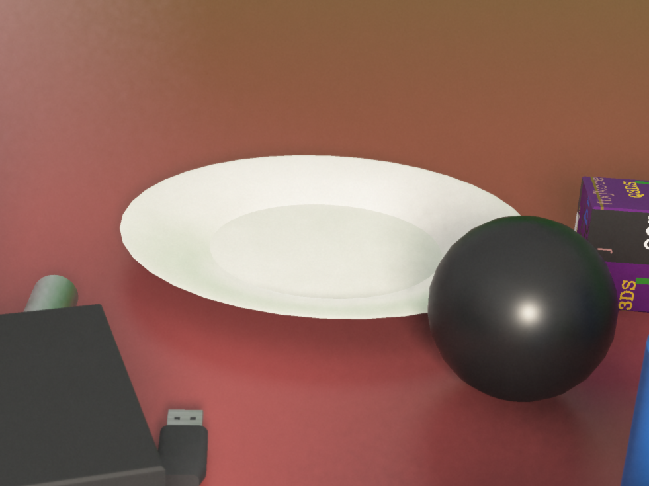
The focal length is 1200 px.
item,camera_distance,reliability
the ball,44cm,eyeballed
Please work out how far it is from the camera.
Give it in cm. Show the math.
True span ≈ 6.4 cm
Edges: (428, 308), (618, 308)
Span in pixels = 618 − 428 = 190 px
Depth = focal length × true span ÷ span in pixels = 1200 × 6.4 ÷ 190 = 40.4 cm
